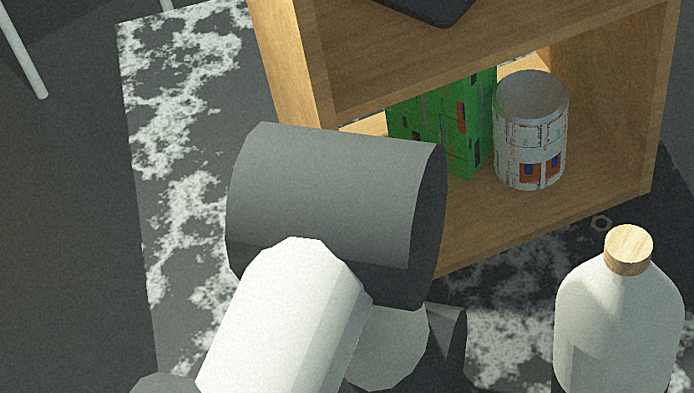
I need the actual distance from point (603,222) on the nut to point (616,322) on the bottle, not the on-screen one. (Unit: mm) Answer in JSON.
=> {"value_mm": 372}
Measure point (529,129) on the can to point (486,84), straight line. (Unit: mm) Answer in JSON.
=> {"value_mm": 67}
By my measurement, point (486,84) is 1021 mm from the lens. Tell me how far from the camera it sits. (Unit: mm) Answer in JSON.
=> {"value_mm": 1021}
